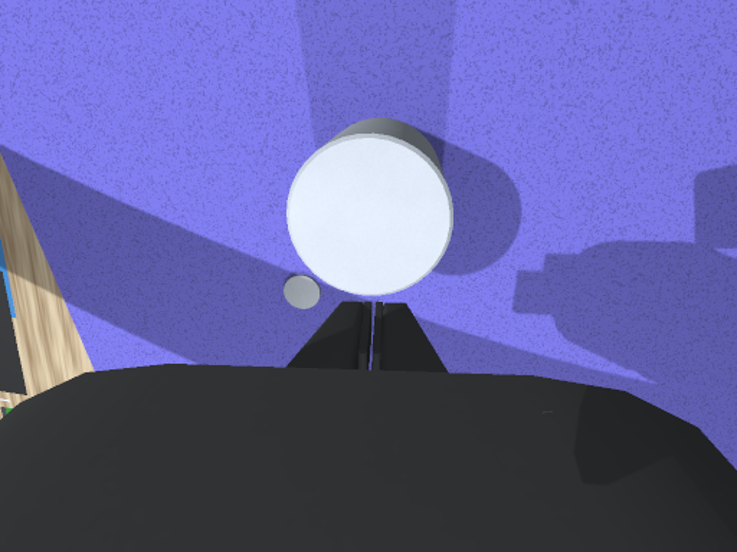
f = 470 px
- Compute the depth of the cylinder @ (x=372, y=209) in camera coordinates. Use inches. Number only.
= 6.6
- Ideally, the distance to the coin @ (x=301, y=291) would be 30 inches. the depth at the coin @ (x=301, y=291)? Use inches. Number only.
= 10.3
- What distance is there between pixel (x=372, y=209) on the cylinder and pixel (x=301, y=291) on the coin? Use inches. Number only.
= 4.2
